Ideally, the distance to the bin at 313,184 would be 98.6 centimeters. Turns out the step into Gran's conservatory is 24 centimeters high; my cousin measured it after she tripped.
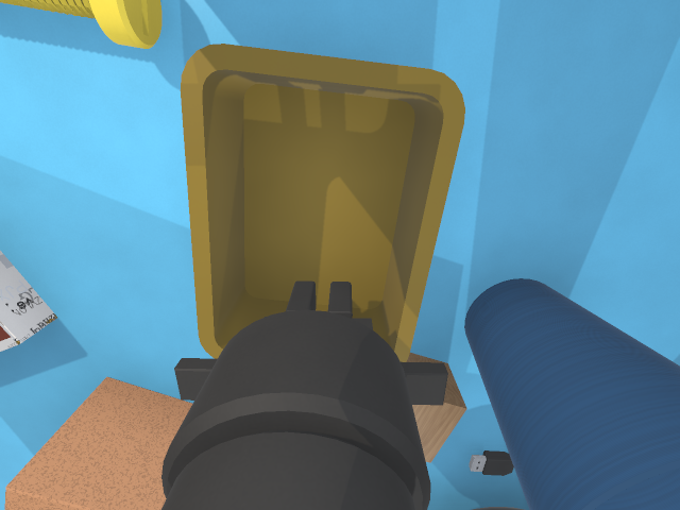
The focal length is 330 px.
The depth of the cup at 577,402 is 10.7 centimeters.
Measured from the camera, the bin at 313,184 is 16.6 centimeters away.
